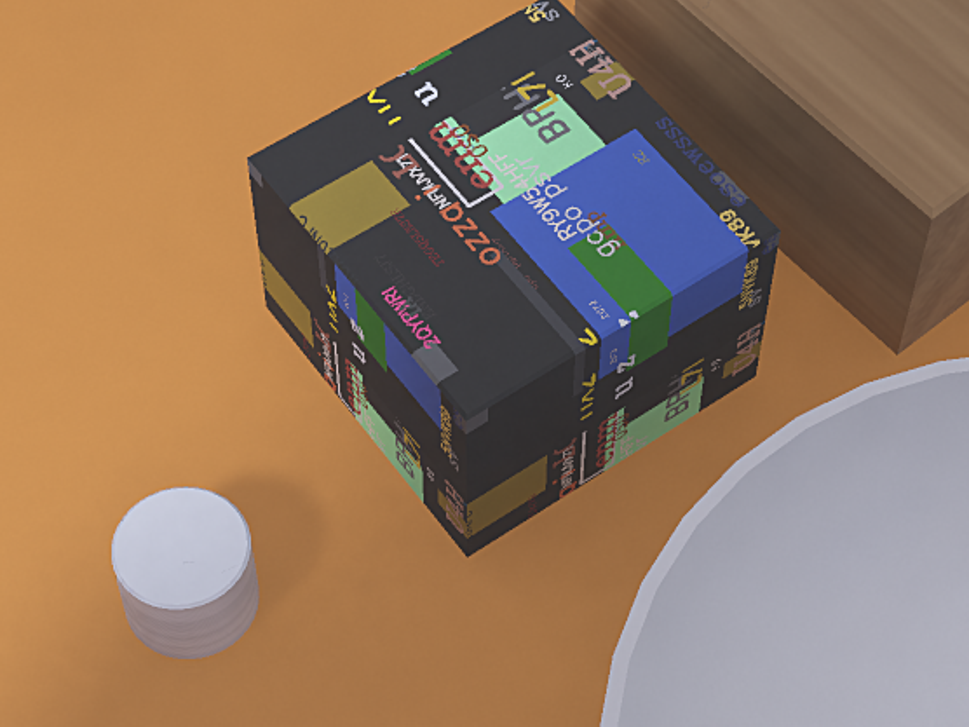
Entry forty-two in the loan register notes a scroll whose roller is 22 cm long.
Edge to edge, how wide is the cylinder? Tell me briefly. Around 2.6 cm, I'd say.
